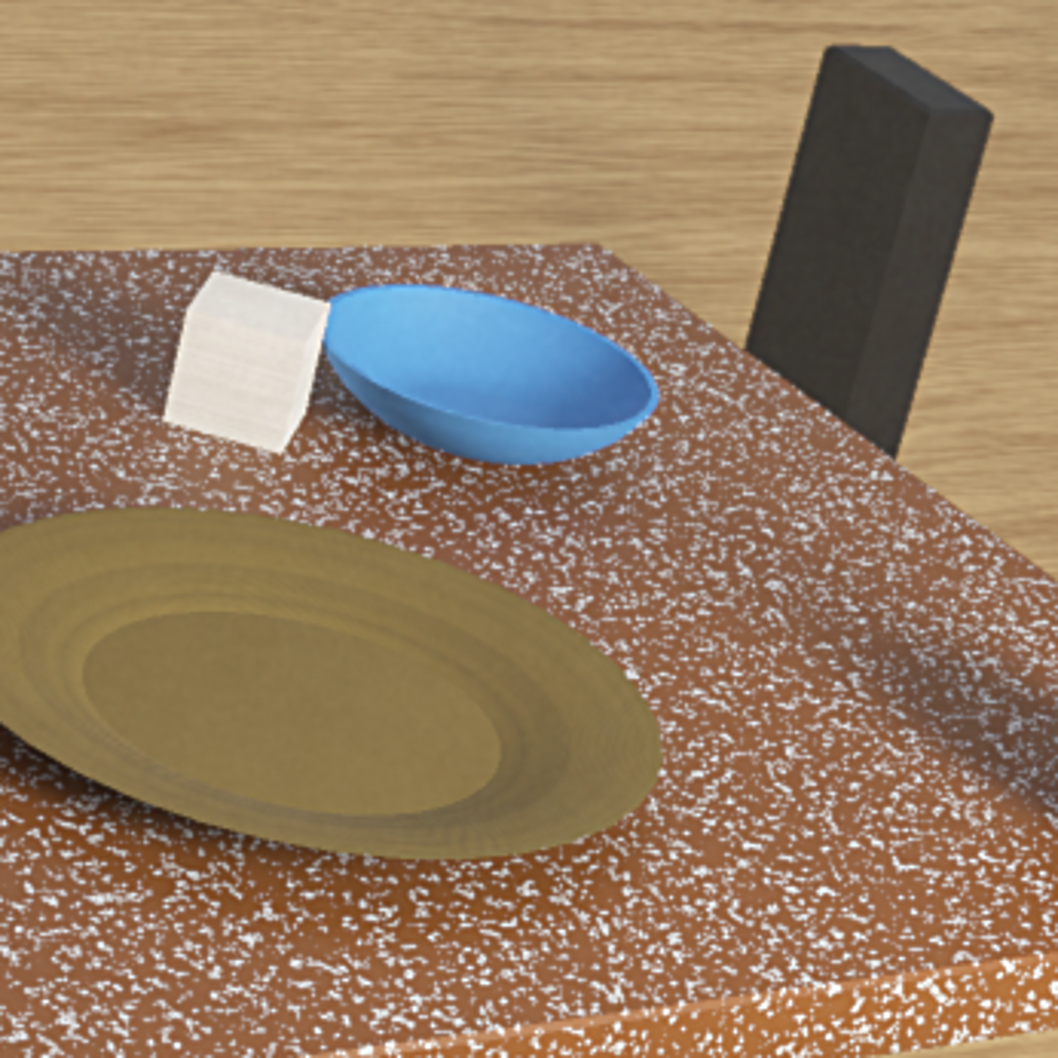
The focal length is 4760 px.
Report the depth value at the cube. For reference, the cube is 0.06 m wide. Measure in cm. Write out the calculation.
Real size = 6.0 cm (from the question)
Edge pixels: (181, 344), (311, 380)
Apparent size = √((311 − 181)² + (380 − 344)²) = 135 px
Distance = focal length × real size / apparent size = 4760 × 6.0 / 135 = 211.6 cm
